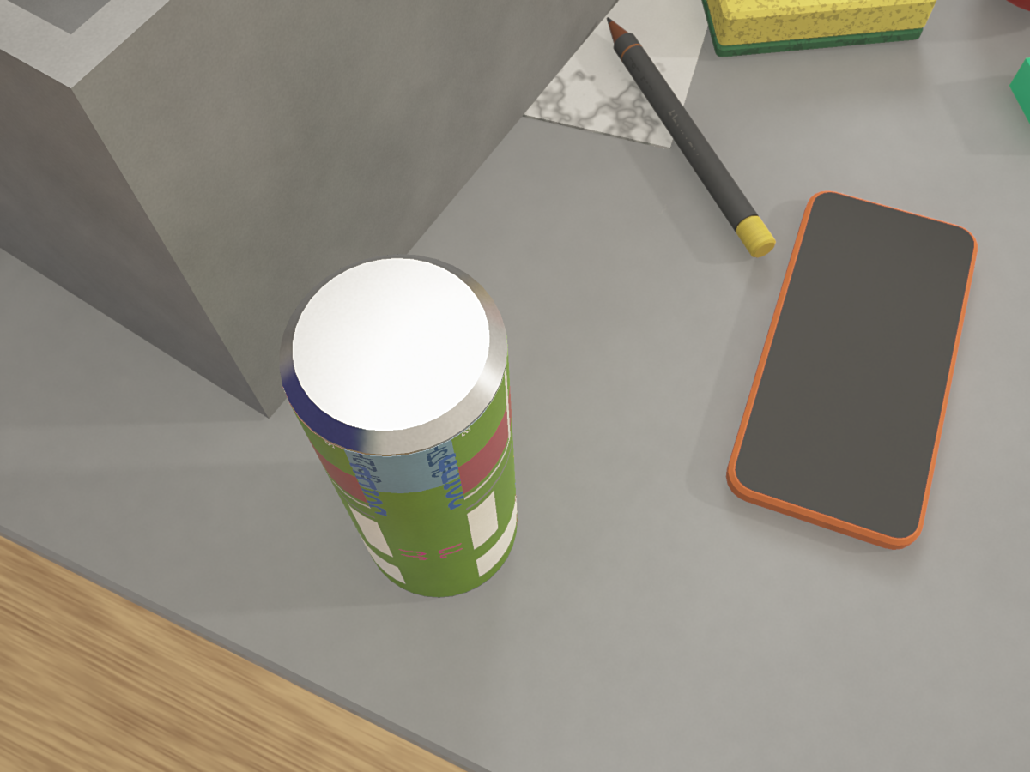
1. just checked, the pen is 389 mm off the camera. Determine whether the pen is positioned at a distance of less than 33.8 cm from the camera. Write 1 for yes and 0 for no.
0
